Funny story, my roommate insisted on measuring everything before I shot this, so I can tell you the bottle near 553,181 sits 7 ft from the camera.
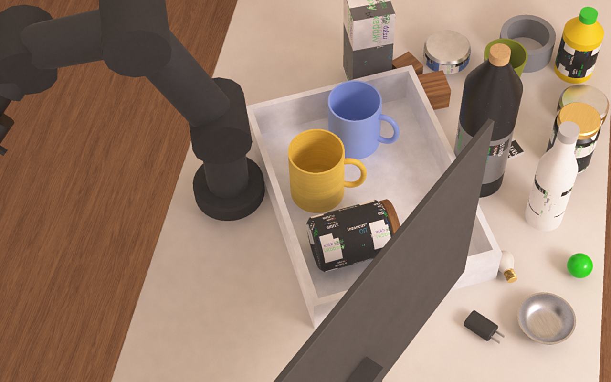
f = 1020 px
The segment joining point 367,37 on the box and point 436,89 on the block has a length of 0.7 ft.
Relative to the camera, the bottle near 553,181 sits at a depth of 7 ft.
